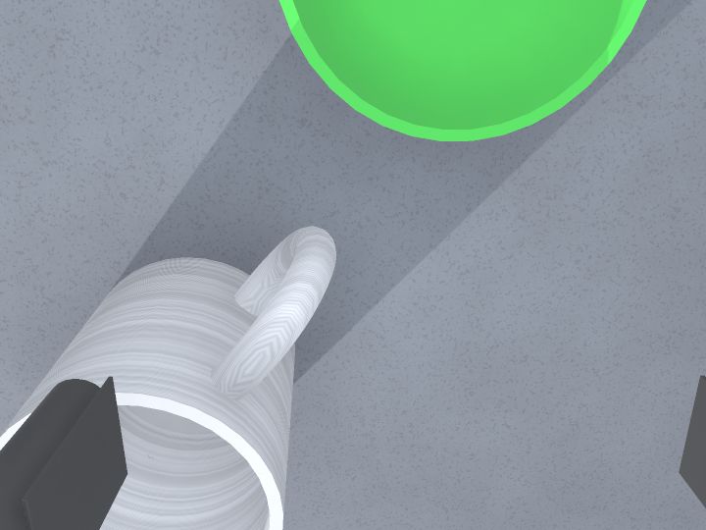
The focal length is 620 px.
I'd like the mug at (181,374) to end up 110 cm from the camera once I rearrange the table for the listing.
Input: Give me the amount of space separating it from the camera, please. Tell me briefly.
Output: Around 13.5 cm.
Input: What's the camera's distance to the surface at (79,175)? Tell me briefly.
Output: Maybe 18.3 cm.
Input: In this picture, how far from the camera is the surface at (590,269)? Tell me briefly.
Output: 20.3 cm, roughly.
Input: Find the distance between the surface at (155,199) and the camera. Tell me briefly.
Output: I'd estimate 18.7 cm.
